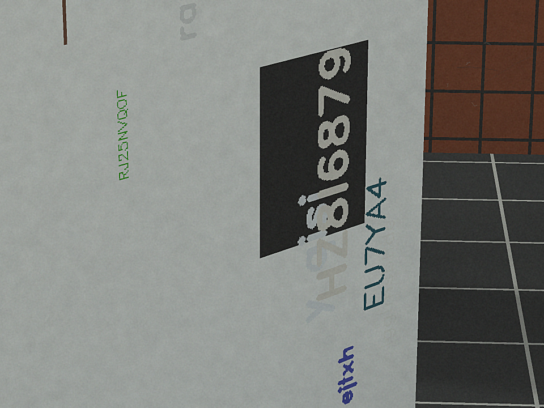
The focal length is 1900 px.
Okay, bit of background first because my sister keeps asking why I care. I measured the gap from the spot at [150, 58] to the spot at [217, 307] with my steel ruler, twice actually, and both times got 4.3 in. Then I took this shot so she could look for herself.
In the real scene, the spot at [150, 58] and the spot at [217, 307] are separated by 4.3 in, point to point.
